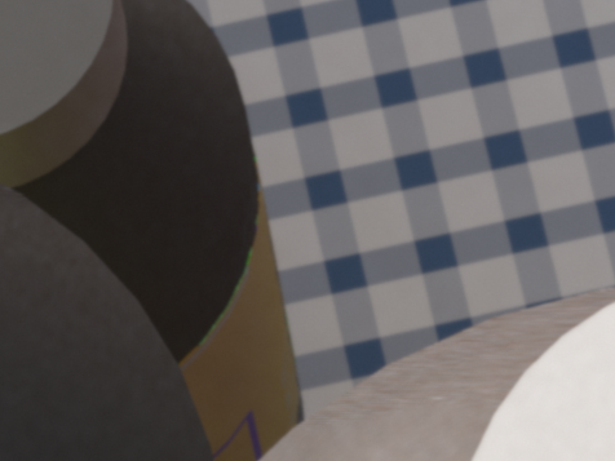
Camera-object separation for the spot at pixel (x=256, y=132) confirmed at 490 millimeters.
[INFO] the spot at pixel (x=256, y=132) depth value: 490 millimeters
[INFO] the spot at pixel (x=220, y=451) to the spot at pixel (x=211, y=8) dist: 73 millimeters
